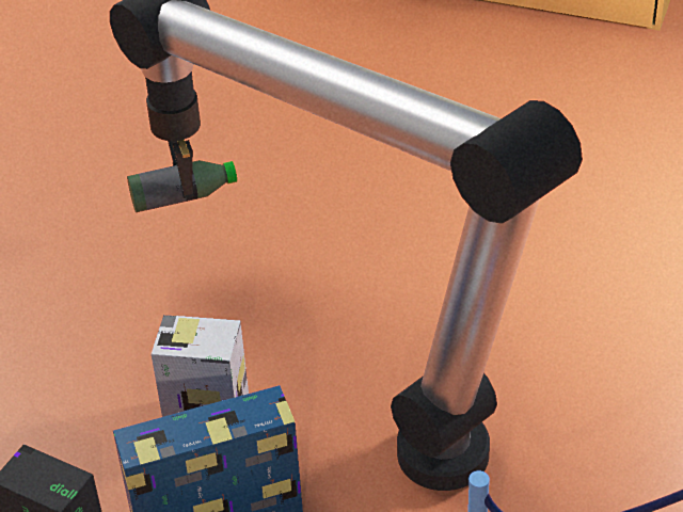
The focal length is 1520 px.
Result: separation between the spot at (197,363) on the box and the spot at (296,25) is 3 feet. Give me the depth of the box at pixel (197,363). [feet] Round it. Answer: 6 feet.
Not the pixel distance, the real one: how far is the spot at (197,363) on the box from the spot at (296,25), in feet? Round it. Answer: 3 feet.
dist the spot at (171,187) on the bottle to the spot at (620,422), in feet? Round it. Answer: 2 feet.
